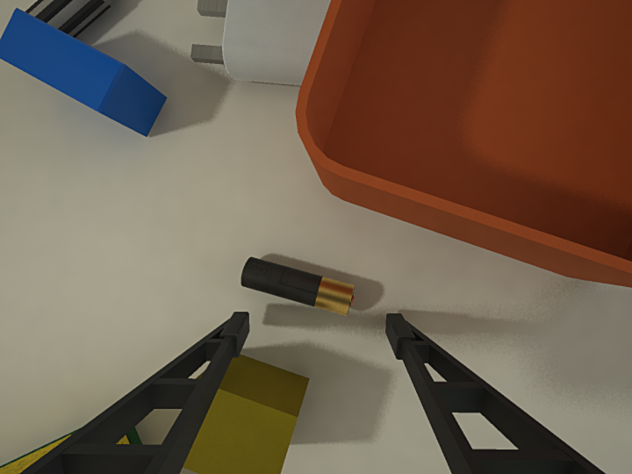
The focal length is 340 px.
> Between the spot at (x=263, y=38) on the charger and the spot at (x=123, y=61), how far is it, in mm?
84 millimetres
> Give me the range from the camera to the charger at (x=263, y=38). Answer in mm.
143 millimetres
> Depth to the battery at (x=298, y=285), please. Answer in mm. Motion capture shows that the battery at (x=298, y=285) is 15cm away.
150 millimetres
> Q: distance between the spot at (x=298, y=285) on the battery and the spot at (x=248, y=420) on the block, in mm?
55 millimetres
